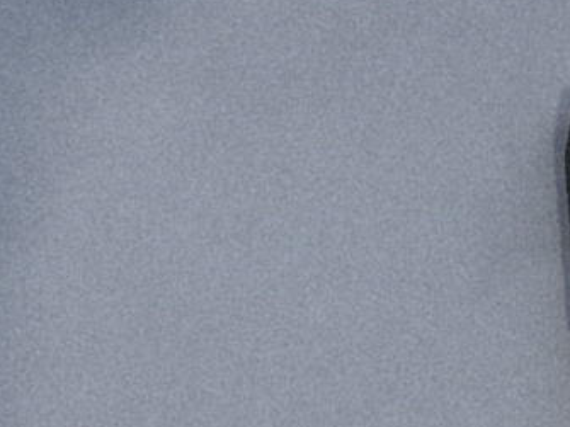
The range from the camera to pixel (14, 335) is 5.2 inches.
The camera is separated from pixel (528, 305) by 6.2 inches.
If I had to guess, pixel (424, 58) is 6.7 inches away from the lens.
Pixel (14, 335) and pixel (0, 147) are 0.9 inches apart.
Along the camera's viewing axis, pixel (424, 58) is 6.4 inches out.
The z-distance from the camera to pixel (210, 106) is 5.9 inches.
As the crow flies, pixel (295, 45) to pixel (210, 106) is 0.6 inches.
